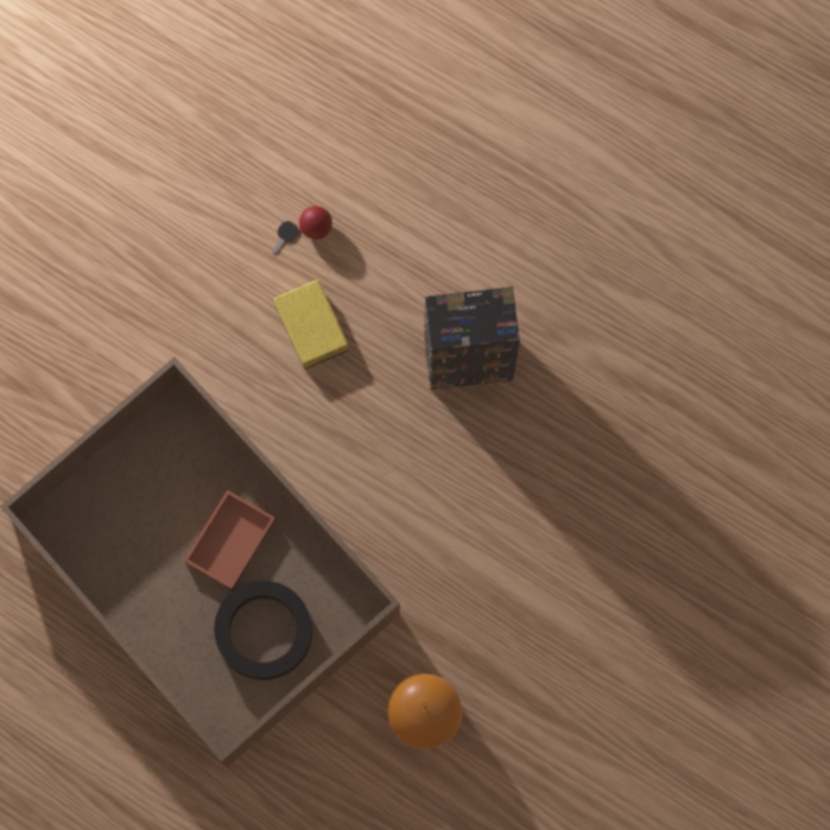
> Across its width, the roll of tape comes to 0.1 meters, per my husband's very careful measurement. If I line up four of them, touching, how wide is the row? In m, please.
0.4 meters.
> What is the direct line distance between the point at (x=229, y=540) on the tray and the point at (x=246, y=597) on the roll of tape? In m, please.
Approx. 0.07 meters.
